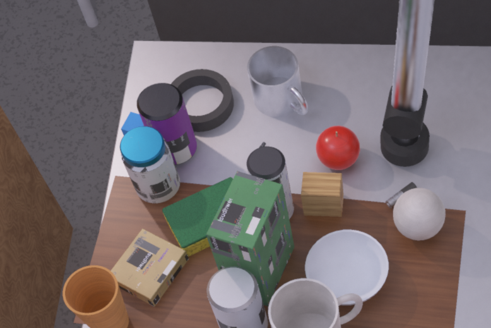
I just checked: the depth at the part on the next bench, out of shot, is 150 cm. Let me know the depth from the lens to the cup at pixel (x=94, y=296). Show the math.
Actual size ≈ 10.8 cm
Edges: (73, 273), (127, 327)
Size in pixels = √((127 - 73)² + (327 - 273)²) = 76 px
Focal length ≈ 990 px
Depth = focal length × actual size / size in pixels = 990 × 10.8 / 76 = 140.7 cm
